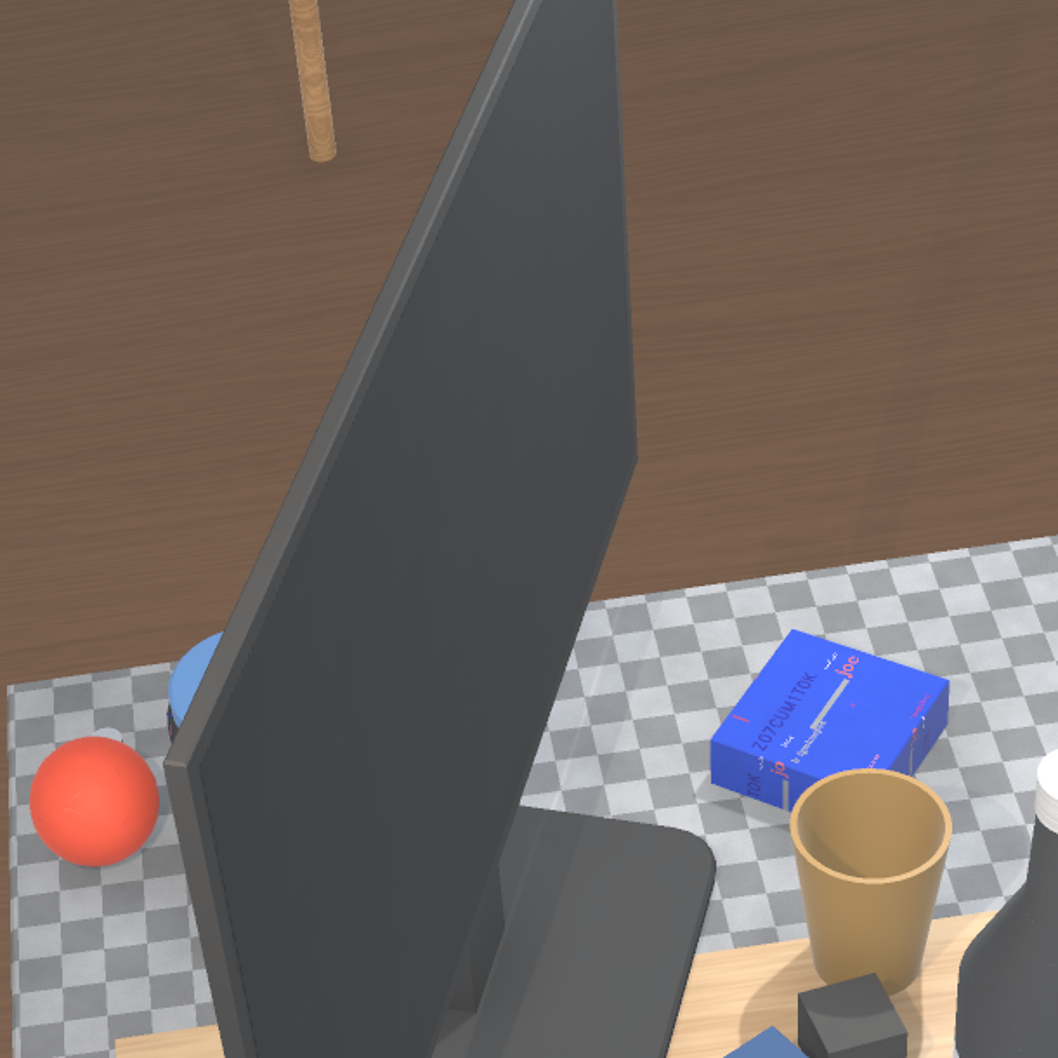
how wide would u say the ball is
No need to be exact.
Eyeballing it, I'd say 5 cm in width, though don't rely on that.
Roughly 6 cm
